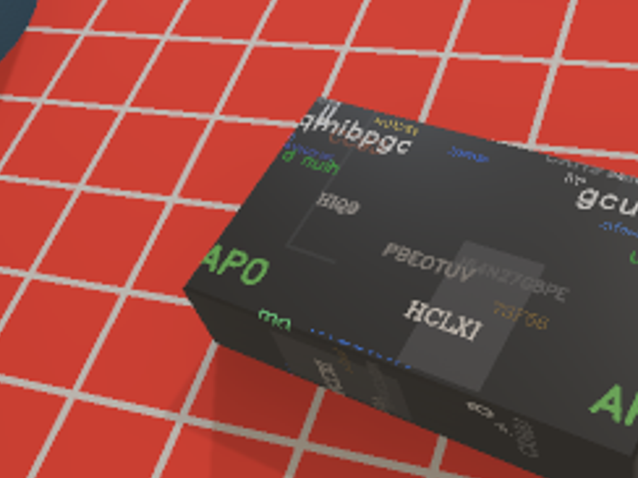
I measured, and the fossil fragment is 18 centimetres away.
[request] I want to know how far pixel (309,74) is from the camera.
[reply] 30.5 centimetres, roughly.
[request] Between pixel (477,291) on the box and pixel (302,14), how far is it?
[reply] Around 13.7 centimetres, point to point.
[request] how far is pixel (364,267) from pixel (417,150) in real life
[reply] About 3.4 centimetres apart.
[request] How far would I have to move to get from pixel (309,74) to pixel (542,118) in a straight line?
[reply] They're about 7 centimetres apart.
